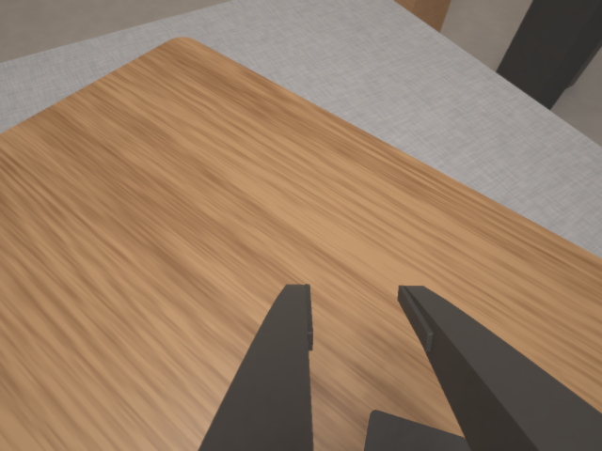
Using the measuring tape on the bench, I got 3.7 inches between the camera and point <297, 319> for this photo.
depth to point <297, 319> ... 3.7 inches.
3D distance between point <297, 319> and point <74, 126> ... 9.9 inches.
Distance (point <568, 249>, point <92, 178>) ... 11.5 inches.
